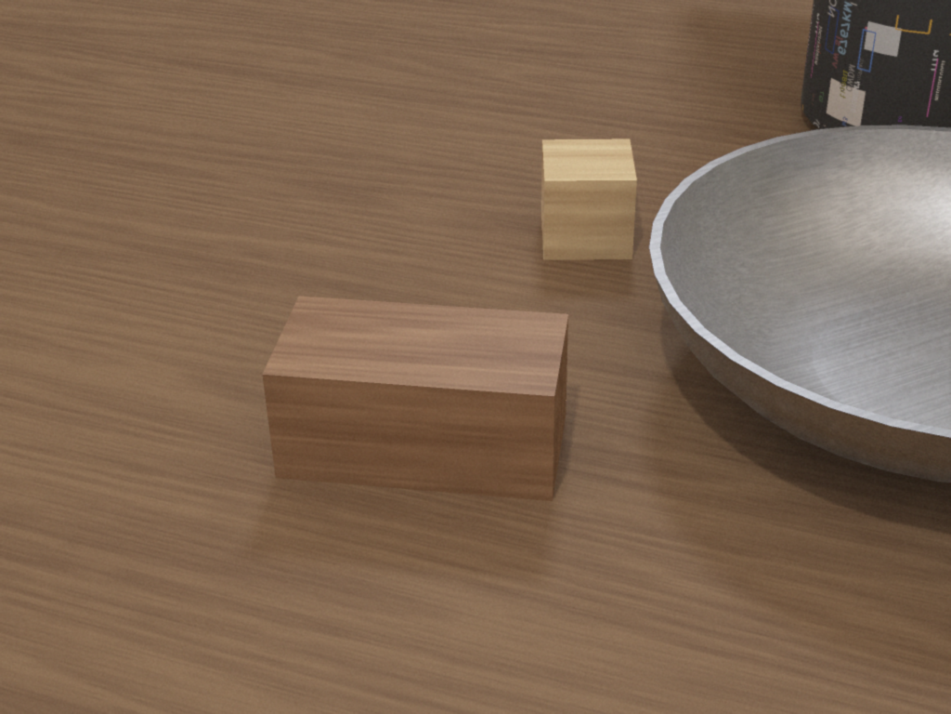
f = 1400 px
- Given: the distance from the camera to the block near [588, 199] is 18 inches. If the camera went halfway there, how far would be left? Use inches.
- 9 inches
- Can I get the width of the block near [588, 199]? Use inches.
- roughly 1.2 inches
